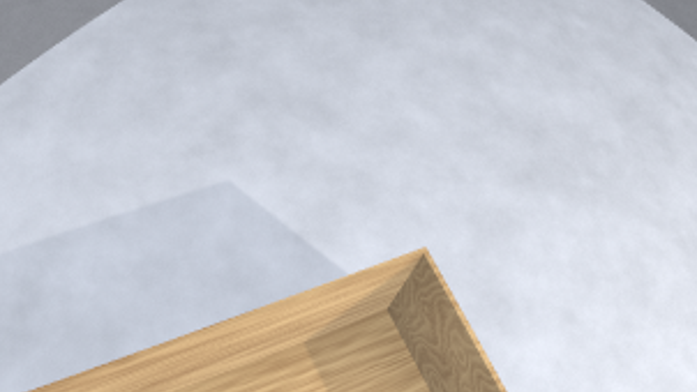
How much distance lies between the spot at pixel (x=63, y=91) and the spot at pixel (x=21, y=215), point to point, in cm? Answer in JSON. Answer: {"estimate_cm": 12}
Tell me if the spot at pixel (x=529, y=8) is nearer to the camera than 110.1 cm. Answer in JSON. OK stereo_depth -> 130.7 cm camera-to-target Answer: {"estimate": false}
